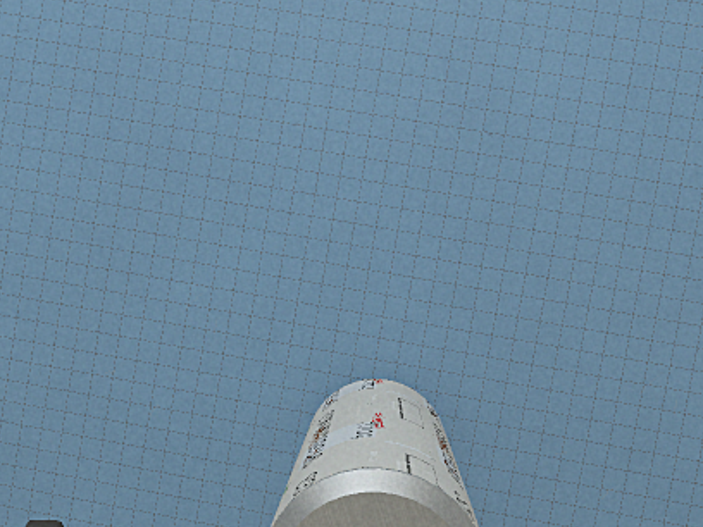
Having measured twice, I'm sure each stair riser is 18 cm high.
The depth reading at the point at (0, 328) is 31.6 cm.
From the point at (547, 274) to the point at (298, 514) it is 16.3 cm.
